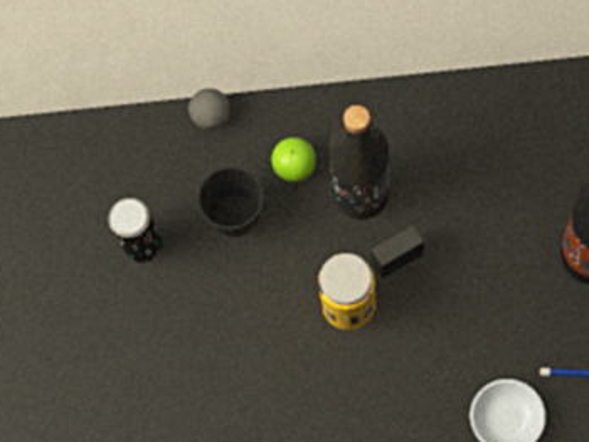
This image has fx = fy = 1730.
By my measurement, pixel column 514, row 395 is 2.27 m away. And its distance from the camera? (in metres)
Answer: 2.27 m
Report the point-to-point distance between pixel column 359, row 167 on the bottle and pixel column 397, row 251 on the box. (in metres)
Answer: ~0.16 m
